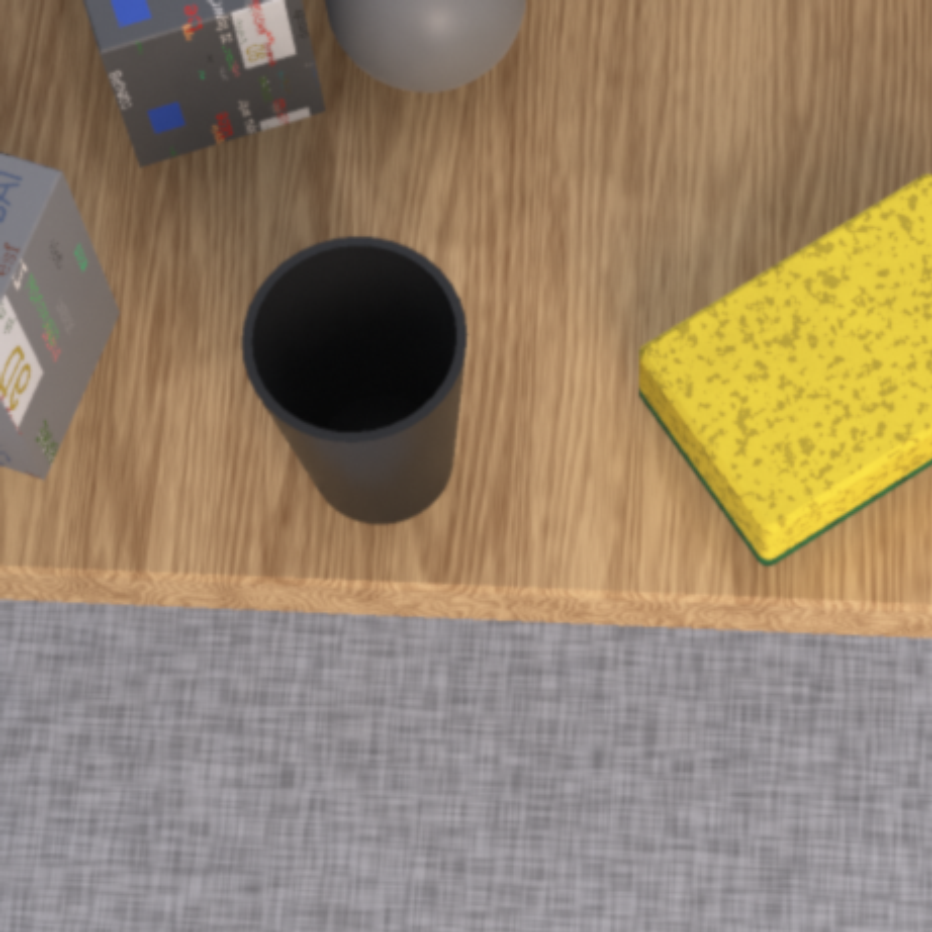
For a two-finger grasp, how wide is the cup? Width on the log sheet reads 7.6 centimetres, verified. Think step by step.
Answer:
True span ~ 7.6 cm (from the question)
Answer: 7.6 cm
